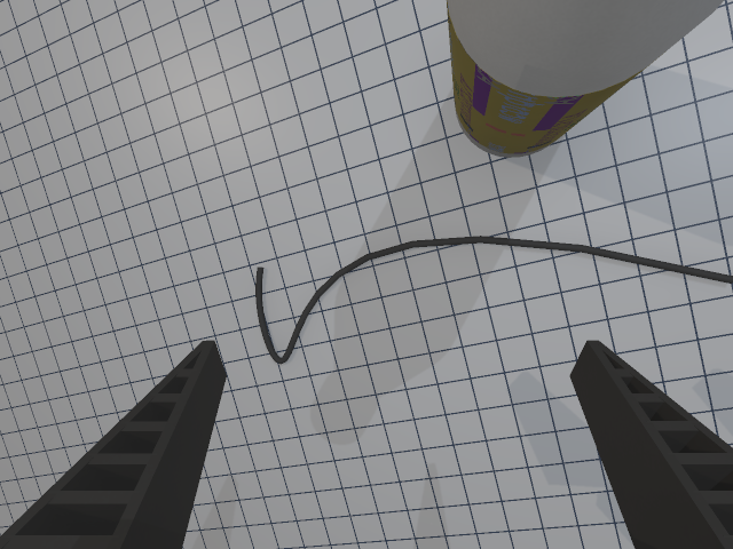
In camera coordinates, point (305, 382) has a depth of 28.2 cm.
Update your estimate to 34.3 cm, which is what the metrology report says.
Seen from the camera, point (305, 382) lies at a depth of 34.3 cm.
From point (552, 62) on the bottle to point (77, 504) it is 16.5 cm.
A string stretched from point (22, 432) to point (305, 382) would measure 31.3 cm.
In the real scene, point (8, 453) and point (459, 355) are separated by 46.8 cm, point to point.
